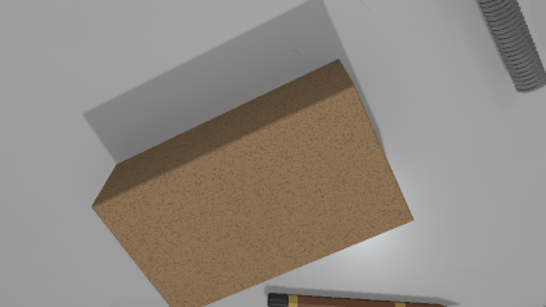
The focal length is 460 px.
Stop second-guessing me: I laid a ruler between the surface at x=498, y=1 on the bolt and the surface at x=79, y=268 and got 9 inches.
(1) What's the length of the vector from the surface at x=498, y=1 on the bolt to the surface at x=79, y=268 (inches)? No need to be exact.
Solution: 9 inches
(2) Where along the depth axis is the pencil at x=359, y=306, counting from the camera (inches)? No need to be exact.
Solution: ~10 inches
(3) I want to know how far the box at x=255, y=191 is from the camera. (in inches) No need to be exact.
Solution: ~7 inches
